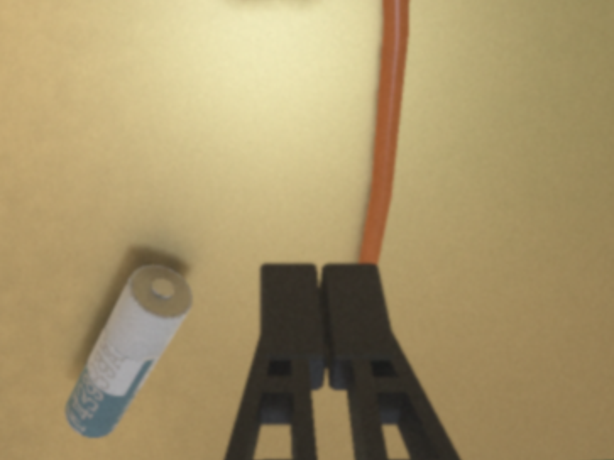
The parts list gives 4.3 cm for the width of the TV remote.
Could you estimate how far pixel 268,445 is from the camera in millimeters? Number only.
245
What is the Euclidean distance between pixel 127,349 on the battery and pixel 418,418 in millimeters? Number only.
113
